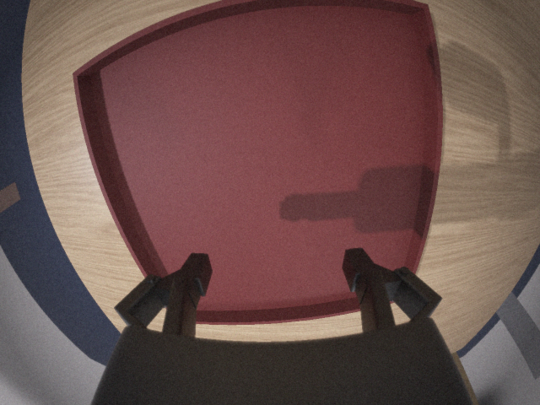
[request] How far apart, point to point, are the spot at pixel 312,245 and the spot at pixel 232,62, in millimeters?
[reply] 141 mm
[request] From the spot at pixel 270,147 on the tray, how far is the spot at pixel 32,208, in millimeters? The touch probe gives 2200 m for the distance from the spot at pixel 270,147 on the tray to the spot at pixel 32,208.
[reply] About 2246 mm, going by the photo. Is 2200 m a typo?
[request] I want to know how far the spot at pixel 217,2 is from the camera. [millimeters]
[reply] 79 mm
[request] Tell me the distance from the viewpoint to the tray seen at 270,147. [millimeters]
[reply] 131 mm
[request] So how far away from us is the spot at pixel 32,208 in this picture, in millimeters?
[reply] 1034 mm
